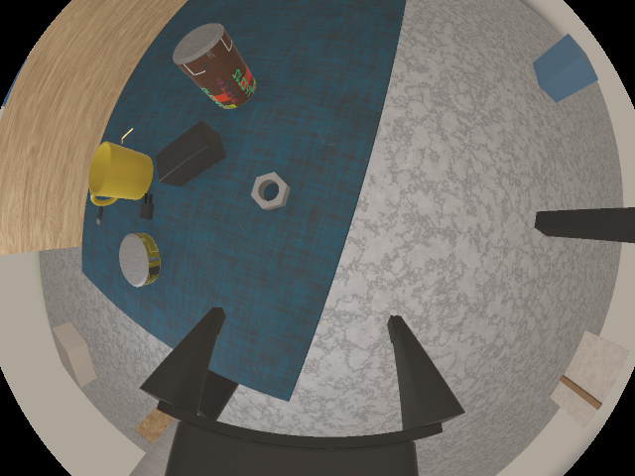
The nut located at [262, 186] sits 24.3 centimeters from the camera.
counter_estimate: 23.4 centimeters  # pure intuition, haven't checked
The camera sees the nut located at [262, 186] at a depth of 24.3 centimeters.
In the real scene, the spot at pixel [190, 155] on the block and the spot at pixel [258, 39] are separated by 25 centimeters, point to point.
